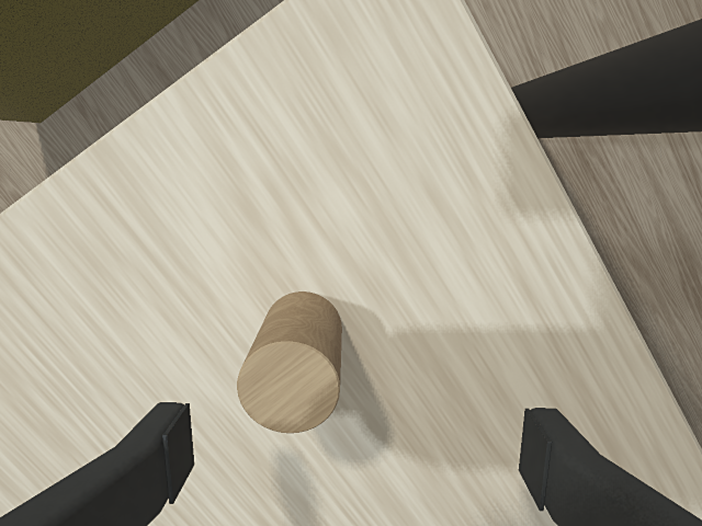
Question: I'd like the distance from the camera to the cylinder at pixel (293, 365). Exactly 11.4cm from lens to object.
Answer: 11.4cm

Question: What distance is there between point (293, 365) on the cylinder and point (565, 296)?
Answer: Approx. 9.8cm

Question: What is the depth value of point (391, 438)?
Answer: Approx. 16.7cm

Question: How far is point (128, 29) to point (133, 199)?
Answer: Approx. 58cm

